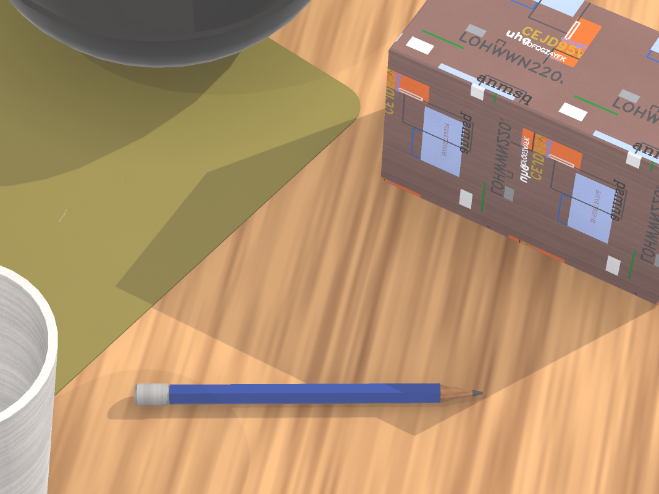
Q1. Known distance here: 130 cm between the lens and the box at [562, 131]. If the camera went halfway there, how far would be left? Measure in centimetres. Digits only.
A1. 65

